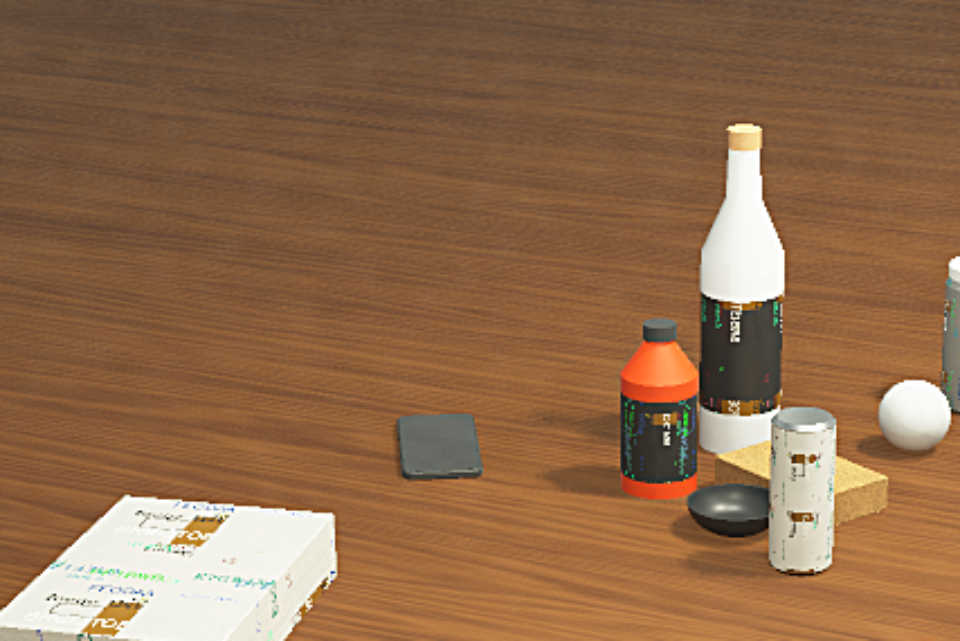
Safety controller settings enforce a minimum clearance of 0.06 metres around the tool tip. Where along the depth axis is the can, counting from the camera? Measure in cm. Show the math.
True size ≈ 5.2 cm
Edges: (769, 490), (832, 492)
Size in pixels = √((832 − 769)² + (492 − 490)²) = 63 px
Focal length ≈ 2650 px
Distance = focal length × true size ÷ size in pixels = 2650 × 5.2 ÷ 63 = 218.7 cm
